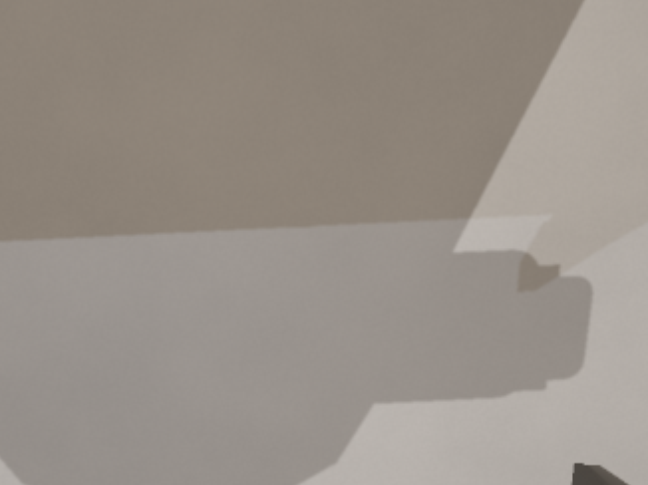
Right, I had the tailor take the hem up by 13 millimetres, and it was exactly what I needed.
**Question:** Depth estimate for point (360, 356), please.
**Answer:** 177 millimetres

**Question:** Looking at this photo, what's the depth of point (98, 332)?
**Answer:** 167 millimetres

